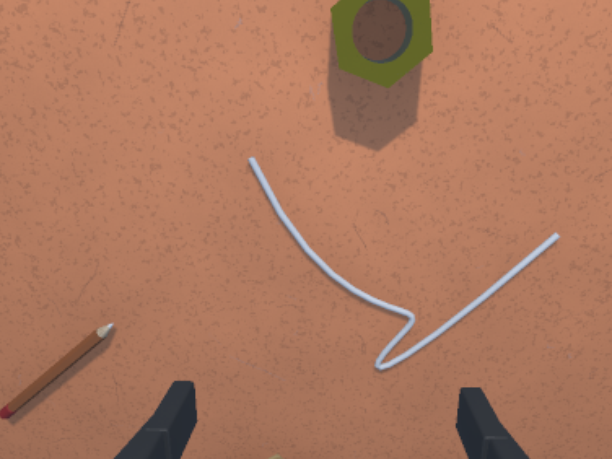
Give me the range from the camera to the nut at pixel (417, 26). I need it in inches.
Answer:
6.8 inches
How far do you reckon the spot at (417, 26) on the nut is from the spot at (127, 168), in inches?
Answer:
6.1 inches
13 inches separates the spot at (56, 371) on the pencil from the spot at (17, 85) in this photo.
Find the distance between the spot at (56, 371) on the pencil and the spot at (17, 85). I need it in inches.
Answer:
13 inches
